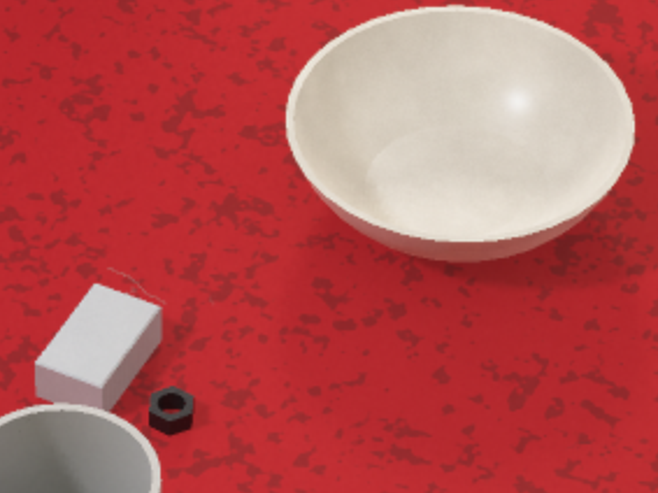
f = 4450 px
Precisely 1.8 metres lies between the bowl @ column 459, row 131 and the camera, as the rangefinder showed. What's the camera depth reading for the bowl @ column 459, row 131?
1.8 metres.
